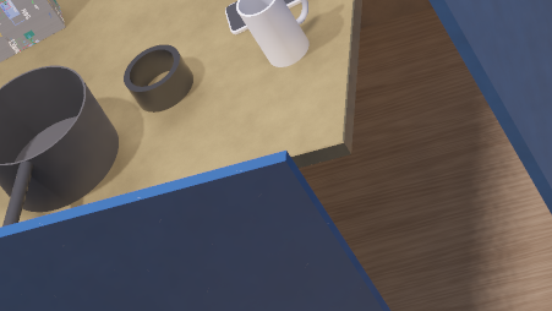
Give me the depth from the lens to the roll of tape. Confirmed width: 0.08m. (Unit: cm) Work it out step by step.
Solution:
Real size ≈ 8.0 cm (as stated)
Opposite edges: (132, 95), (184, 61)
Apparent size = sqrt((184 - 132)^2 + (95 - 61)^2) = 62 px
Focal length ≈ 2820 px
Depth = focal length * real size / apparent size = 2820 * 8.0 / 62 = 363.9 cm
